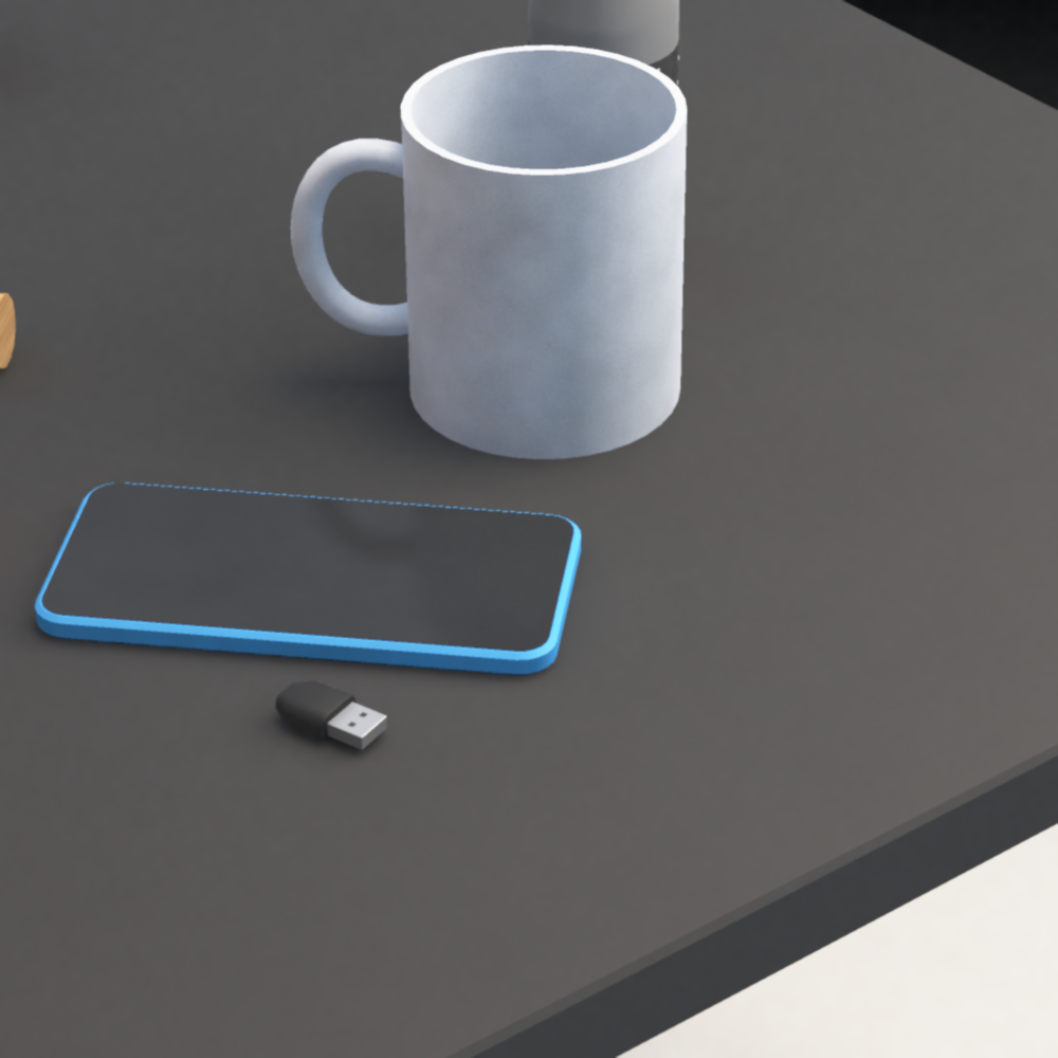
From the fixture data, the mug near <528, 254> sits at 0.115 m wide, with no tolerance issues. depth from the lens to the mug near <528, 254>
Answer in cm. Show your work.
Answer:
Real span: about 11.5 cm (from the question)
Opposite edges: (292, 246), (683, 255)
Span in pixels = sqrt((683 - 292)^2 + (255 - 246)^2) = 391 px
Focal length: about 3200 px
Distance from the camera = focal length * real span / span in pixels = 3200 * 11.5 / 391 = 94.1 cm
